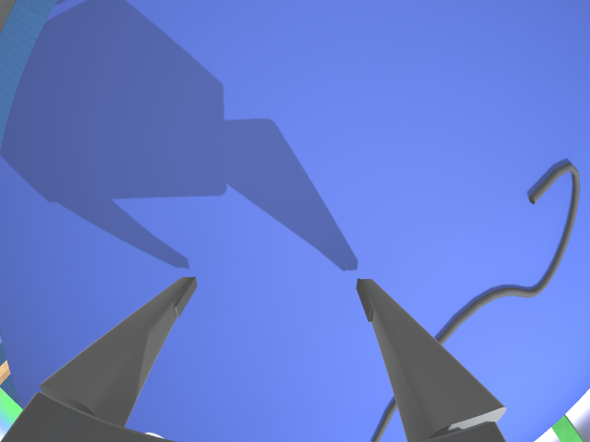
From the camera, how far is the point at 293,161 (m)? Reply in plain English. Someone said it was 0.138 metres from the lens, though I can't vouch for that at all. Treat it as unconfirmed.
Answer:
The z-distance from the camera to the point at 293,161 is 0.12 metres.
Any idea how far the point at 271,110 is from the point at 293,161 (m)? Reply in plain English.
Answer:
A string stretched from the point at 271,110 to the point at 293,161 would measure 0.025 metres.
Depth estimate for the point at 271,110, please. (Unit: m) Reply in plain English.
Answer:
The distance between the lens and the point at 271,110 is 0.113 metres.
